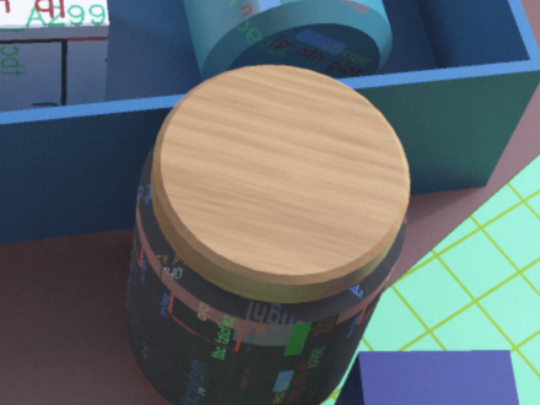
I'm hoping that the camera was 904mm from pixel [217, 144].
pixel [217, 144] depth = 383mm
